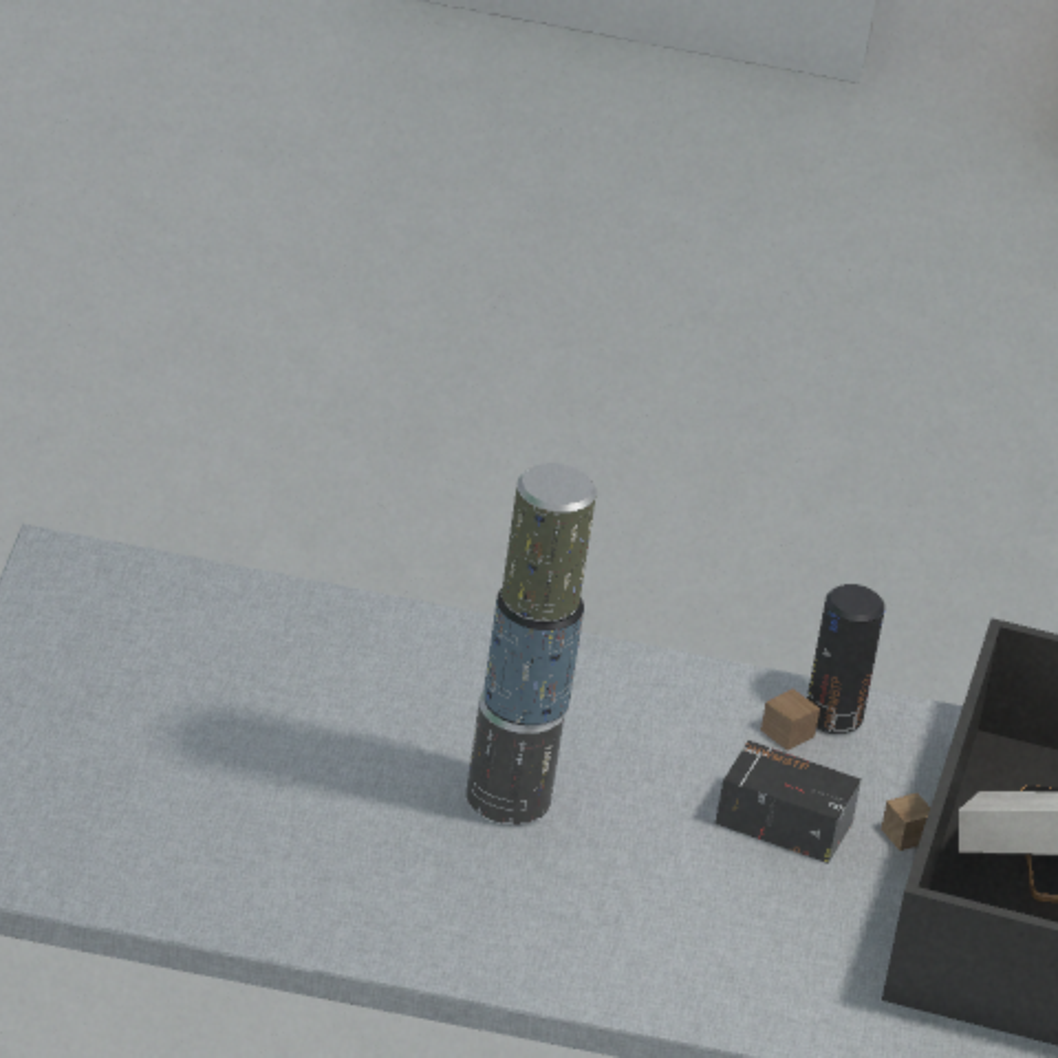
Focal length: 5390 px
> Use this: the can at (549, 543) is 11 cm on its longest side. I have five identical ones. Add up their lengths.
It works out to 55 cm.
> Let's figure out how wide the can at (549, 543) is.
The can at (549, 543) measures 5 cm across.
